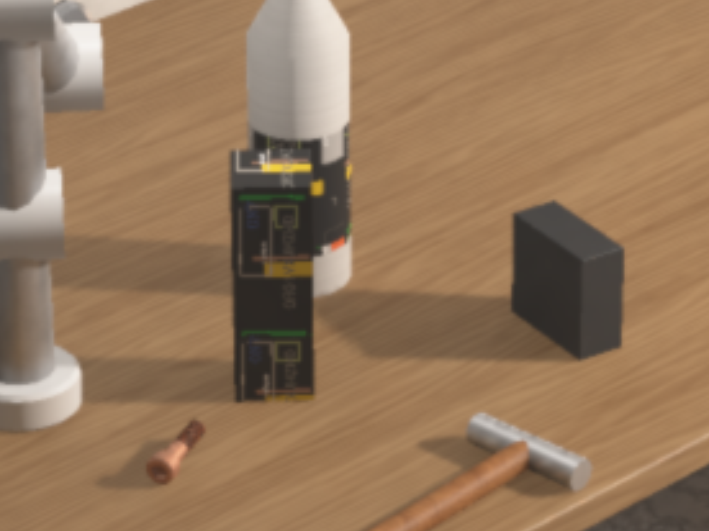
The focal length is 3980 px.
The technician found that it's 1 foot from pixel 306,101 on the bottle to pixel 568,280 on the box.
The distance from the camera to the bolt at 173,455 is 12 feet.
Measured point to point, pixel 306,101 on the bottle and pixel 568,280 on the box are 1 foot apart.
